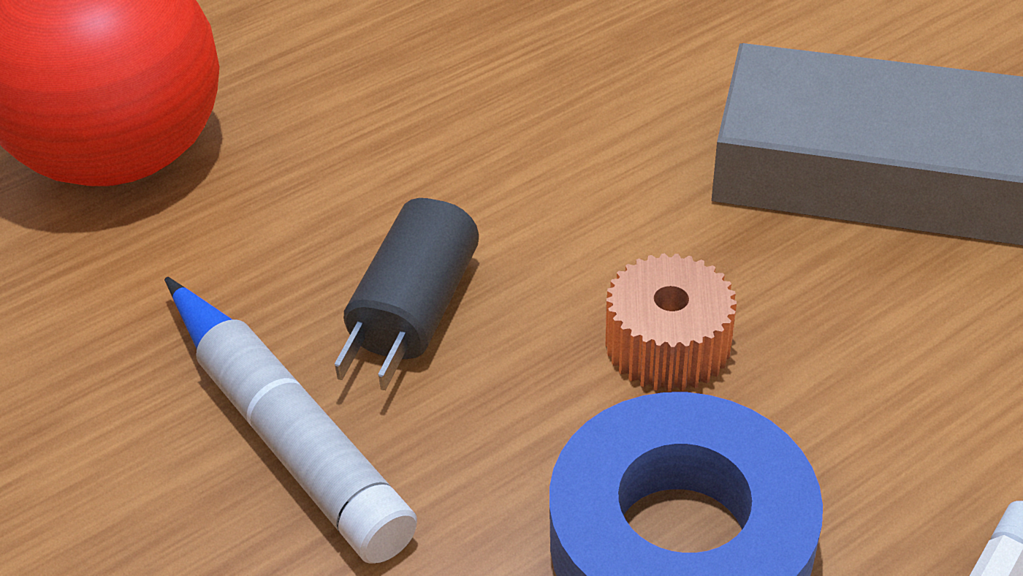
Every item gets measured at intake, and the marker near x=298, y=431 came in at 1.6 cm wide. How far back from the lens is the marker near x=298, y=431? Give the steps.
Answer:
Actual size ≈ 1.6 cm (as stated)
Endpoints: (259, 435), (307, 393)
Size in pixels = sqrt((307 - 259)^2 + (435 - 393)^2) = 64 px
Focal length ≈ 1390 px
Distance from the camera = focal length * actual size / size in pixels = 1390 * 1.6 / 64 = 34.8 cm
